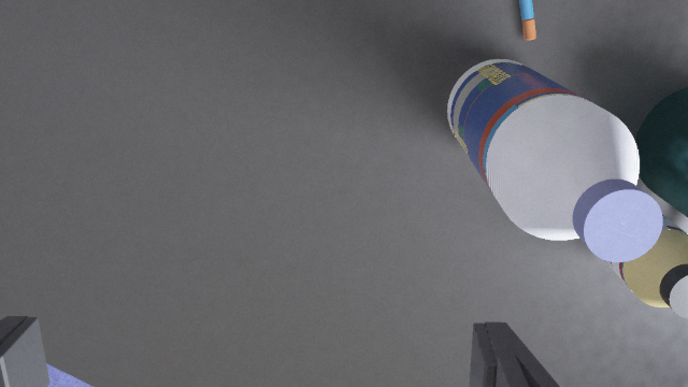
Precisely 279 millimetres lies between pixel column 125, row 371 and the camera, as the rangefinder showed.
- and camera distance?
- 279 millimetres
